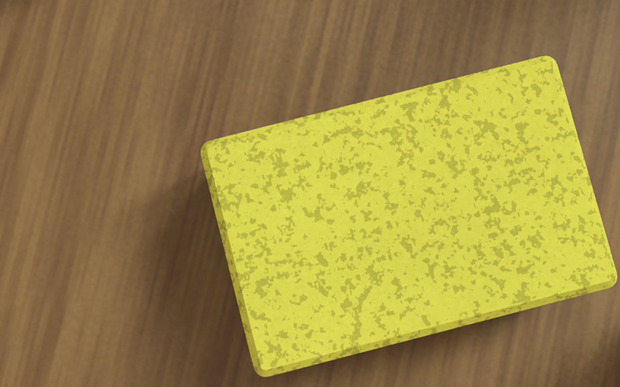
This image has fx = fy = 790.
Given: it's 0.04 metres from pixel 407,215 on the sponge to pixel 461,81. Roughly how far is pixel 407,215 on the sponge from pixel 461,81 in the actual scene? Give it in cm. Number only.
4
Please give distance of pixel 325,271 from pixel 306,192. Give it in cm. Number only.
2.2
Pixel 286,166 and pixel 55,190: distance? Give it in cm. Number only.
8.6
